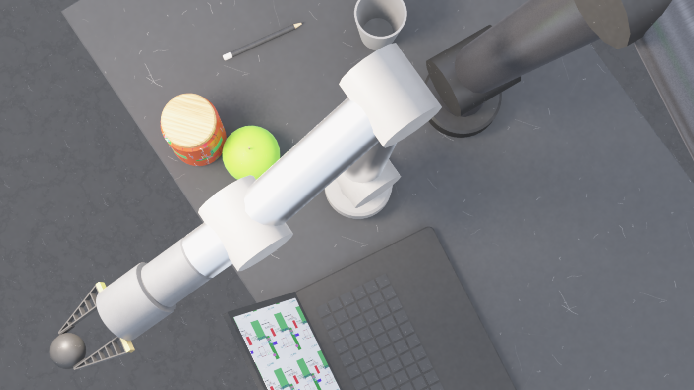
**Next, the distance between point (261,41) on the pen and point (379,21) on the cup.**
17.9 centimeters.

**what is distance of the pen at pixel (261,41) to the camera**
163.6 centimeters.

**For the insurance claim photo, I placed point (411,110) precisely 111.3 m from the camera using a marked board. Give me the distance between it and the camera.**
111.3 m can't be right. It looks like about 111.3 centimeters.

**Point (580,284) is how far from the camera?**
159.3 centimeters.

